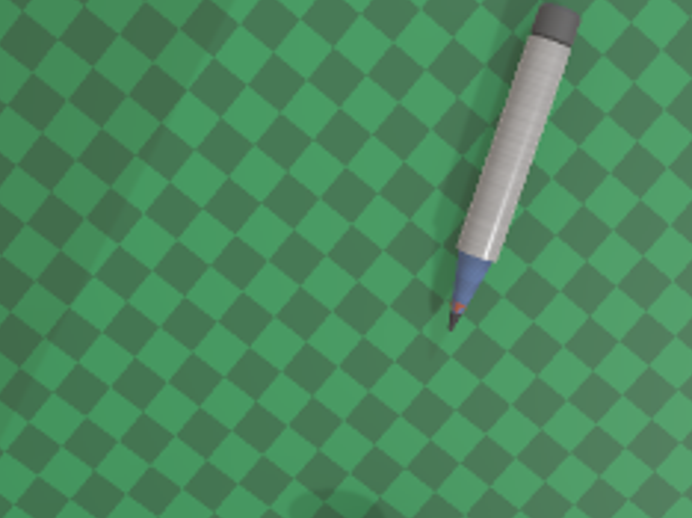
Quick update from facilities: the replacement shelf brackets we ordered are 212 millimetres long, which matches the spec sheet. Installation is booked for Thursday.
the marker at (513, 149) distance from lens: 216 millimetres.
